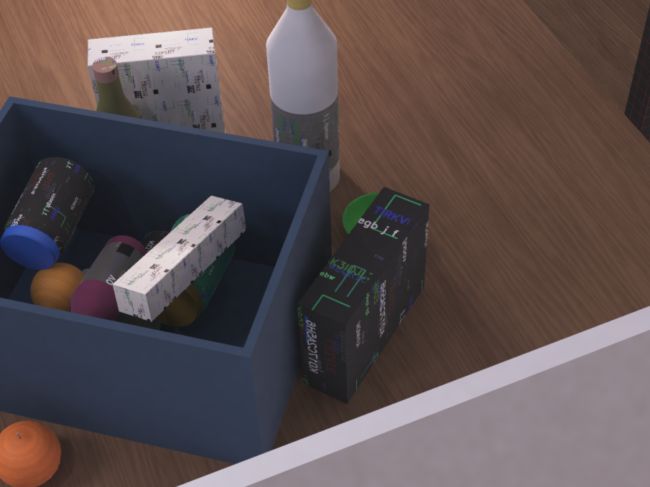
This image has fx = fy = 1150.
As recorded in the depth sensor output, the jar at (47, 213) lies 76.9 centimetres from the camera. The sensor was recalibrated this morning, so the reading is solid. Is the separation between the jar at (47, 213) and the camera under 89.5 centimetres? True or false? True.
